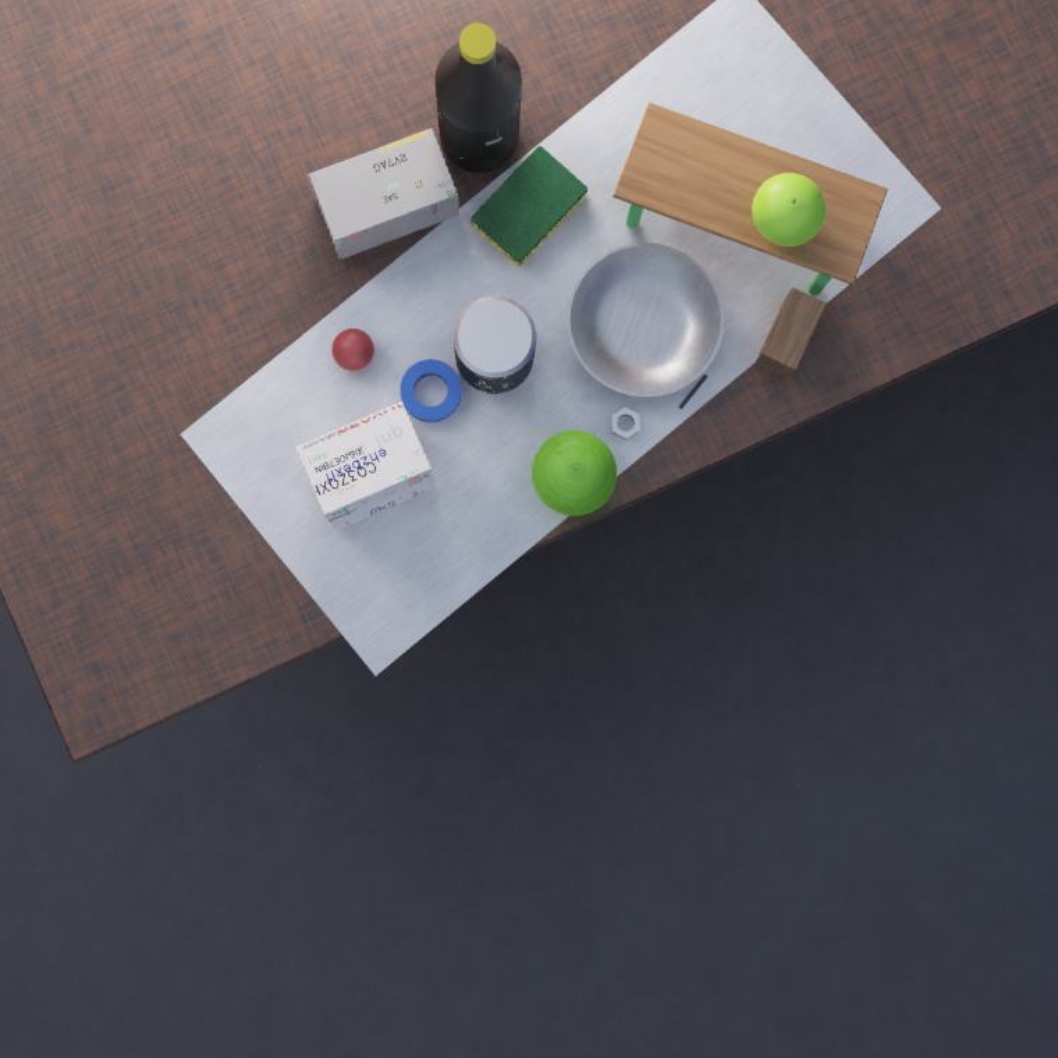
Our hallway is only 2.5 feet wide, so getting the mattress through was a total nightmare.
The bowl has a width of 0.5 feet.
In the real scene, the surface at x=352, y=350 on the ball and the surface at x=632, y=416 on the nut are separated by 0.9 feet, point to point.
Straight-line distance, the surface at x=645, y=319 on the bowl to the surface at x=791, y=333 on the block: 0.5 feet.
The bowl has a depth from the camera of 6.9 feet.
